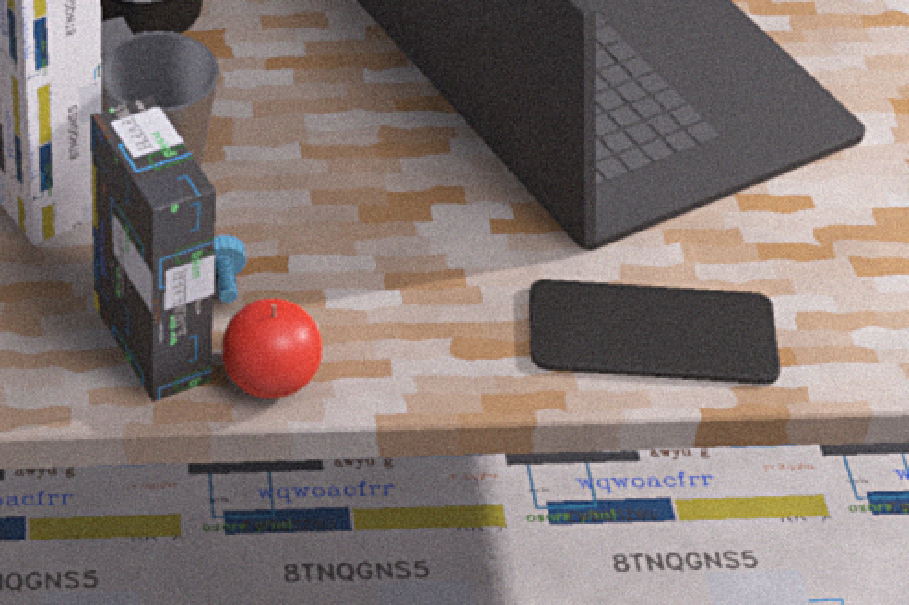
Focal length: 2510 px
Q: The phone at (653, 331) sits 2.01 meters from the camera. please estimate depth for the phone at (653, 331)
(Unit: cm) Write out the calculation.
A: Depth ≈ 201.0 cm (given)
There's nothing to calculate: the depth is 201.0 cm.
